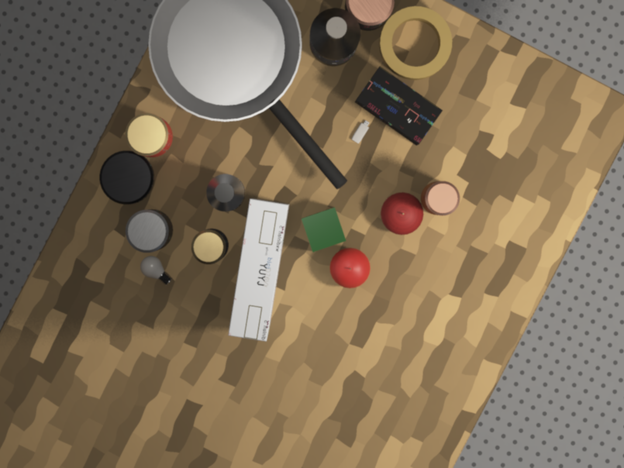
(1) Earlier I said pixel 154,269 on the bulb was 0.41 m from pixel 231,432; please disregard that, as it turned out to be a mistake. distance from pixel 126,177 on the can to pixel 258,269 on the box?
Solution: Approx. 0.37 m.
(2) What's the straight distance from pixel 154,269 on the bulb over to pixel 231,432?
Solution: Approx. 0.29 m.
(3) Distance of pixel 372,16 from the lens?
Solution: Approx. 3.27 m.
